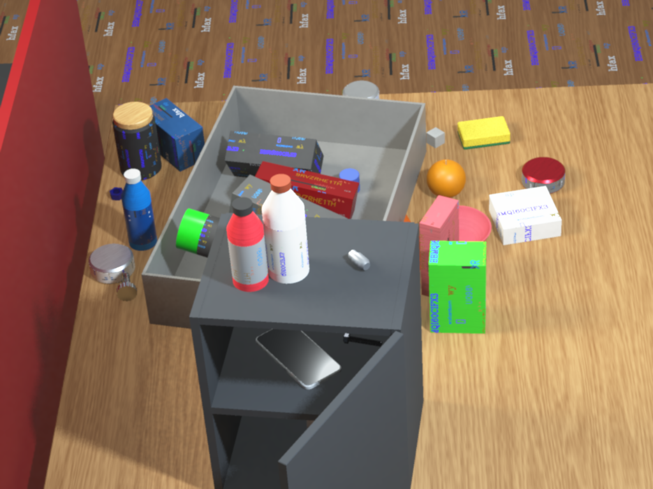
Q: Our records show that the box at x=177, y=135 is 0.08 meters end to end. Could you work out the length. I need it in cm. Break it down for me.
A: Actual size ≈ 8.0 cm (your figure)
There's nothing to calculate: the length is 8.0 cm.
